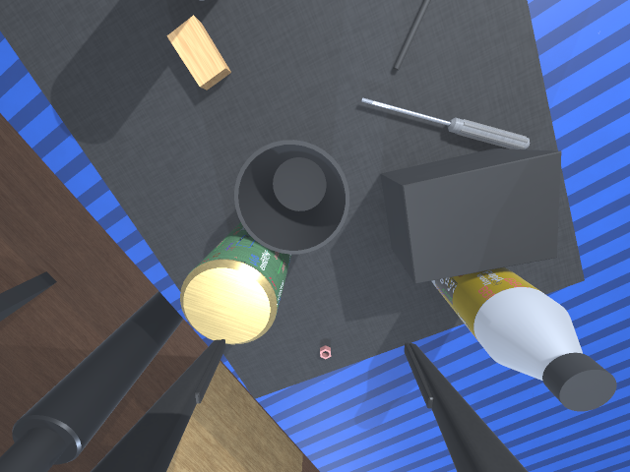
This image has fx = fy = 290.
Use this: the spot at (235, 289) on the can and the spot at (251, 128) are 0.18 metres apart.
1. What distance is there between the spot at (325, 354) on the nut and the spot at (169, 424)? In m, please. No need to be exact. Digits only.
0.33
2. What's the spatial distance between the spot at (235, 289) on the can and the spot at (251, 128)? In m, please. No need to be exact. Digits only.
0.18
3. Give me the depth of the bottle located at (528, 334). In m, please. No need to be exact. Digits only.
0.21
